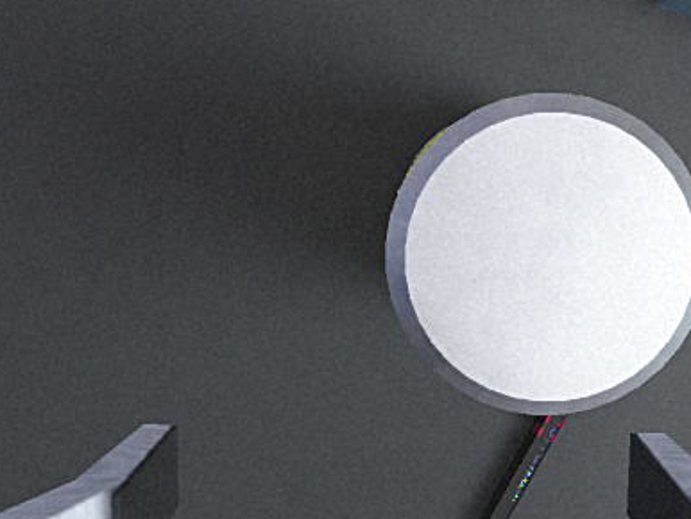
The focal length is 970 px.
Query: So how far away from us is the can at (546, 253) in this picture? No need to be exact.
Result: 7 in
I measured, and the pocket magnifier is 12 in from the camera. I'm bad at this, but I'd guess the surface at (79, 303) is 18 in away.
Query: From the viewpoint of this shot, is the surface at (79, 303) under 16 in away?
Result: Yes
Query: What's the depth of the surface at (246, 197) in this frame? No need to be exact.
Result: 12 in
